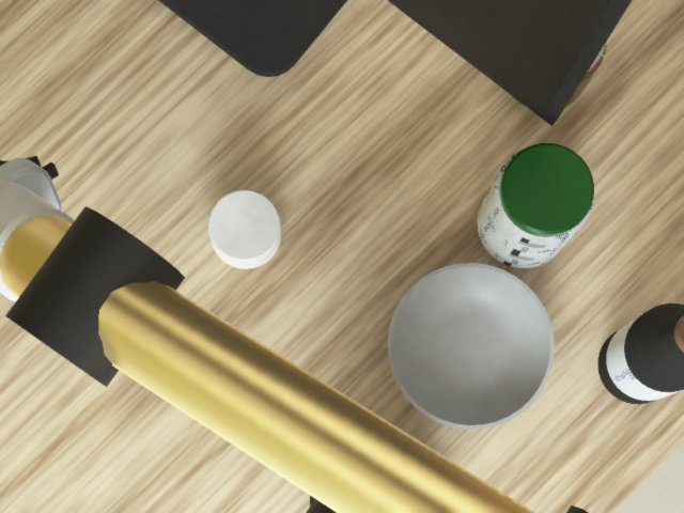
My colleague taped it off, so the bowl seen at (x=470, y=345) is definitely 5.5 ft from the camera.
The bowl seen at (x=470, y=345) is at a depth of 5.5 ft.
